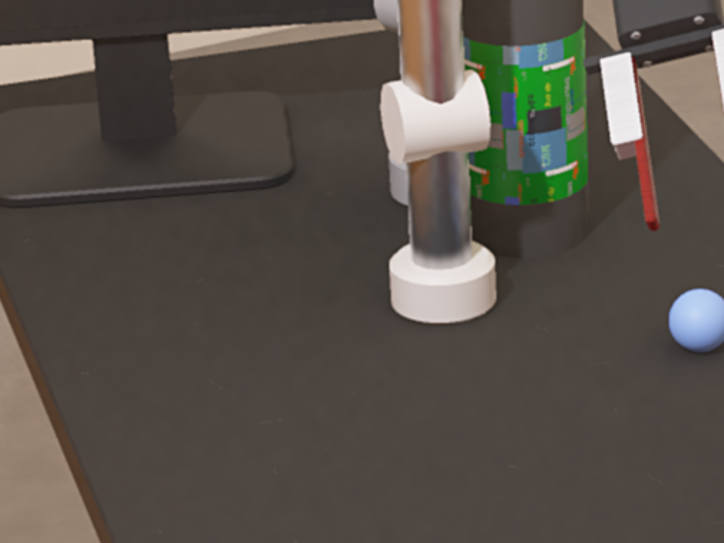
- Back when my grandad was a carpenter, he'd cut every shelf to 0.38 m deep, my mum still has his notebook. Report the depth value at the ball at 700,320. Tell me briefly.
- Its depth is about 2.03 m.
